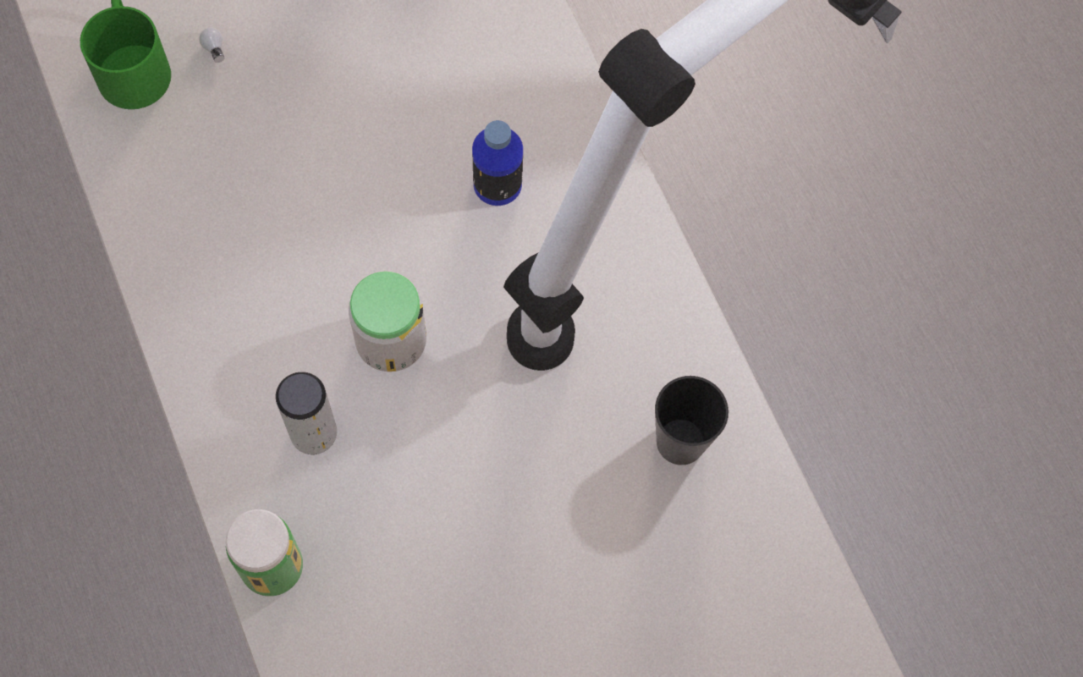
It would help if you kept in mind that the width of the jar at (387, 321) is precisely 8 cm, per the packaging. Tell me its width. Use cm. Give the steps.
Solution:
True span = 8.0 cm (as stated)
No estimate is needed, so the answer is 8.0 cm.
